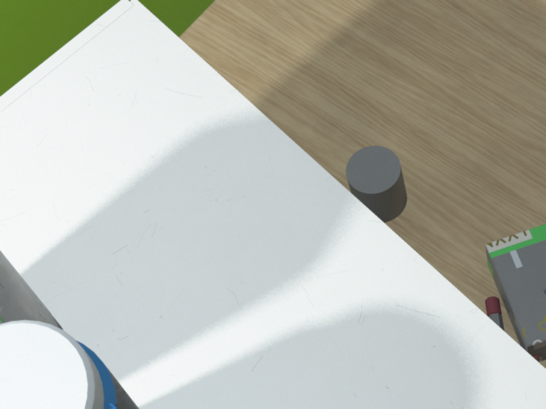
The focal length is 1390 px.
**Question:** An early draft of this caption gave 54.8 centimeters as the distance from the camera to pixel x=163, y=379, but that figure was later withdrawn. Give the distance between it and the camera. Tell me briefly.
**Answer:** Roughly 61.3 centimeters from the viewpoint.

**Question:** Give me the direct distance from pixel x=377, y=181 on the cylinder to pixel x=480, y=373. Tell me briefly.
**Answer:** About 29.1 centimeters.

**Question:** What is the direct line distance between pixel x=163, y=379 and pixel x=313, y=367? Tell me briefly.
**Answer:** Around 6.7 centimeters, point to point.

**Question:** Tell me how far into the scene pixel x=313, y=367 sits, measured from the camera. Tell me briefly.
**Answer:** Roughly 60.2 centimeters.

